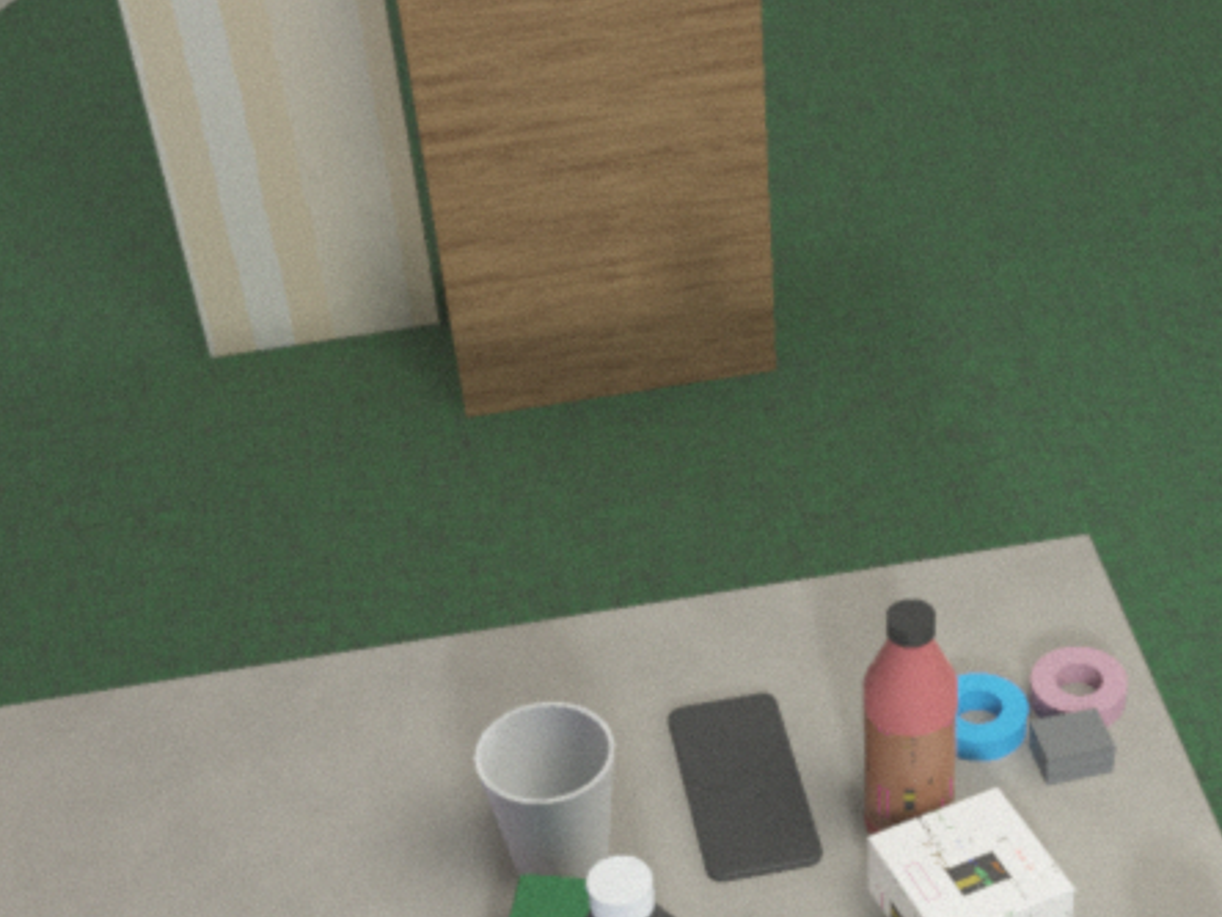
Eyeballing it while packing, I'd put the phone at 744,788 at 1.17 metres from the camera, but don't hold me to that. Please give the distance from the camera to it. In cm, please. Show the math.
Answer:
Actual size ≈ 7.3 cm
Edges: (690, 801), (796, 773)
Size in pixels = √((796 − 690)² + (801 − 773)²) = 110 px
Focal length ≈ 2290 px
Distance from the camera = focal length × actual size ÷ size in pixels = 2290 × 7.3 ÷ 110 = 152.0 cm
